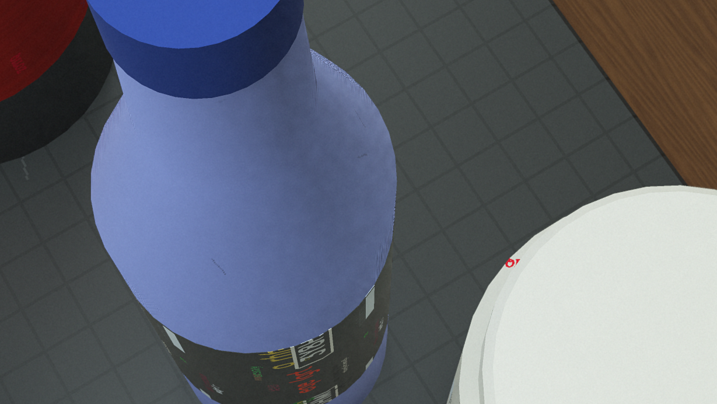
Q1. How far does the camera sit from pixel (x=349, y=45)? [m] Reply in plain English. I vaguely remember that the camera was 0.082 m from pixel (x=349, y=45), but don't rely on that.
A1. About 0.435 m from the camera.

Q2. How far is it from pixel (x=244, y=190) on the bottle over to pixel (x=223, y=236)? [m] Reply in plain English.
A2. Roughly 0.013 m.

